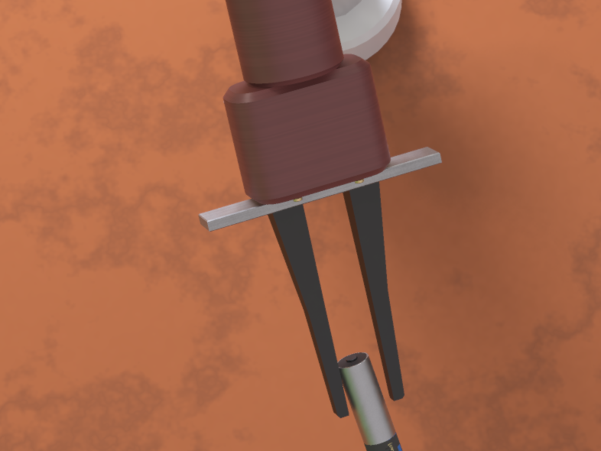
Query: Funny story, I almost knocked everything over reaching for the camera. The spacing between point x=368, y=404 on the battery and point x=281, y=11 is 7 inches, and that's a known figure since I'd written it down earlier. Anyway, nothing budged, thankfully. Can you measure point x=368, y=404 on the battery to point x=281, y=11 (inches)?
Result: 7
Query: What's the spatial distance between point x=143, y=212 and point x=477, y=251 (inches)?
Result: 7
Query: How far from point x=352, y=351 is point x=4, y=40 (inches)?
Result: 11
